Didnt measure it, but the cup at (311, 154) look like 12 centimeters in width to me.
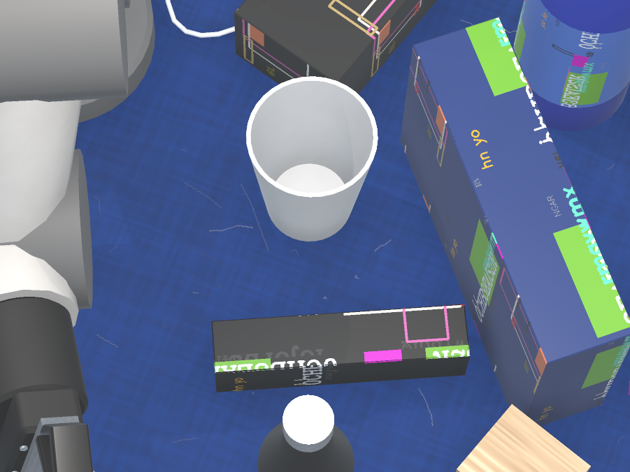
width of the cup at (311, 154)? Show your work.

Distance from the camera: about 143.3 cm
Edges: (256, 176), (377, 136)
Apparent size = sqrt((377 - 256)^2 + (176 - 136)^2) = 127 px
Focal length: about 2160 px
Real size = distance from the camera * apparent size / focal length = 143.3 * 127 / 2160 = 8.4 cm
